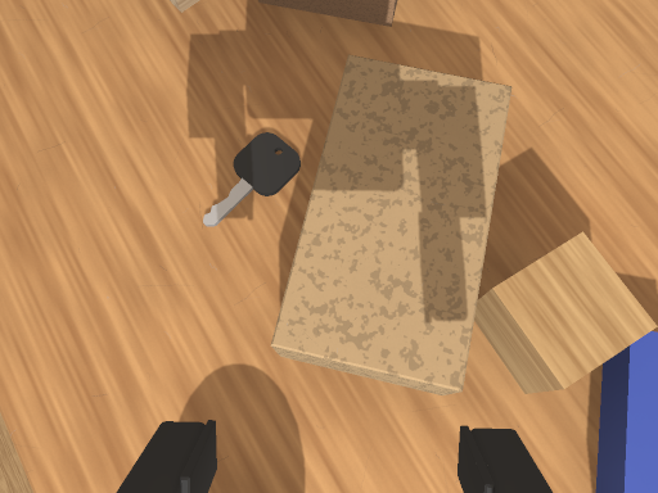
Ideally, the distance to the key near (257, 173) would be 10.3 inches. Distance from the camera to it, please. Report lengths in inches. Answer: Estimated at 10.6 inches.
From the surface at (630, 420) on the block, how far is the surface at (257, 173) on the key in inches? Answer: The distance is about 7.5 inches.
